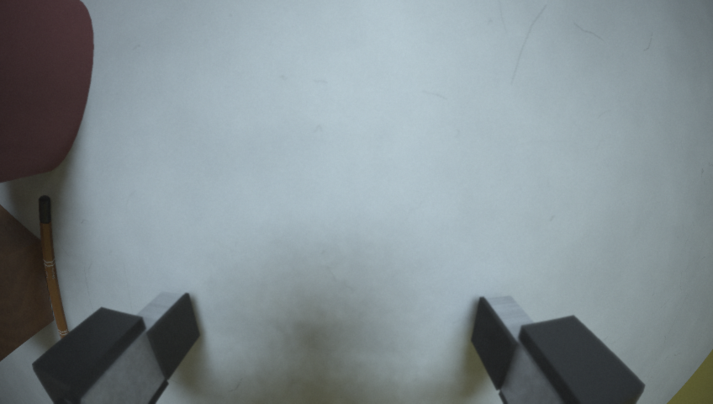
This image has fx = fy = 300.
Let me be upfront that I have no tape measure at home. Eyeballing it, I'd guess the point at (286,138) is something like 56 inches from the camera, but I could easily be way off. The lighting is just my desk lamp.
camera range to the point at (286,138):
3.6 inches
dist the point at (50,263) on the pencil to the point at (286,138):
6 inches
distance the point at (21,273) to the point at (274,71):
6.9 inches
